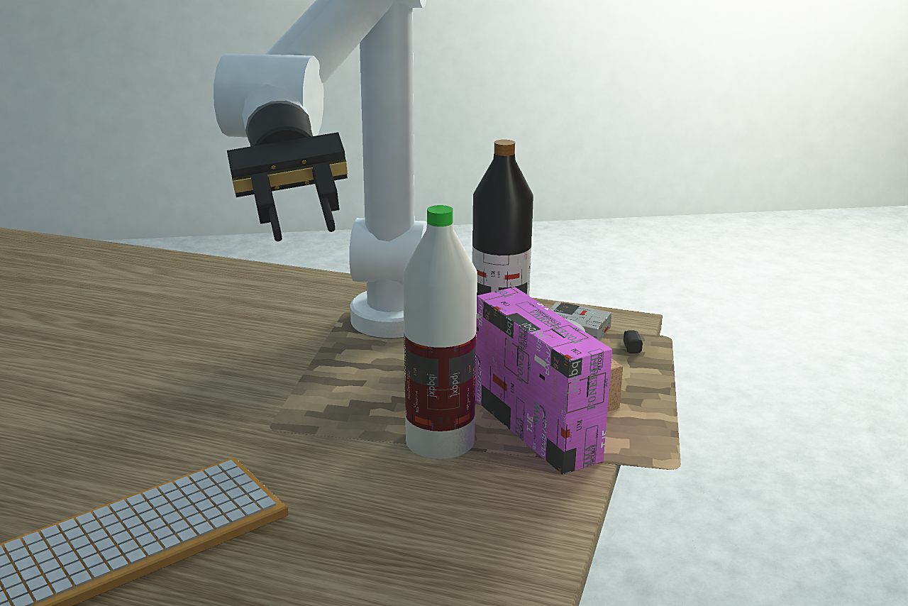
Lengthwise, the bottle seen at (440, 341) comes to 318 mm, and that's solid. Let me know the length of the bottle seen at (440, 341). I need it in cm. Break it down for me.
Physical size = 31.8 cm (your figure)
Answer: 31.8 cm
